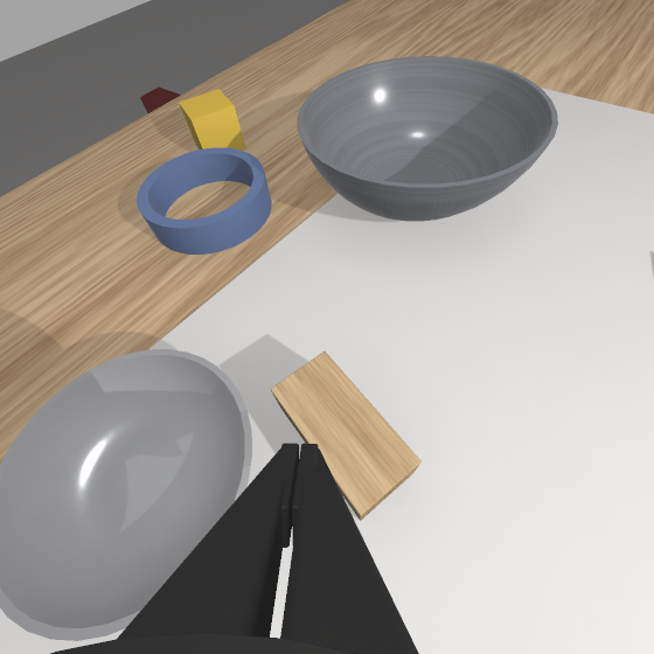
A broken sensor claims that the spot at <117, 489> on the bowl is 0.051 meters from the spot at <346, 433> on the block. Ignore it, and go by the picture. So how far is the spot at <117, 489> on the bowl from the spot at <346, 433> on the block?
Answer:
0.108 meters
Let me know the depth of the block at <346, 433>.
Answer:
0.138 meters
